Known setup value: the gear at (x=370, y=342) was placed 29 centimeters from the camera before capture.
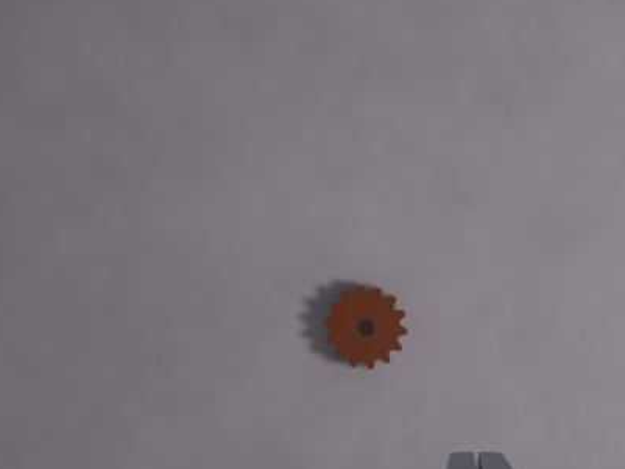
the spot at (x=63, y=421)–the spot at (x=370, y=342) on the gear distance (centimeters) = 13.9
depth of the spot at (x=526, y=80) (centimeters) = 30
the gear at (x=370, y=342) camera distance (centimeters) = 29
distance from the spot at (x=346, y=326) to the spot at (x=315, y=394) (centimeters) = 3.5
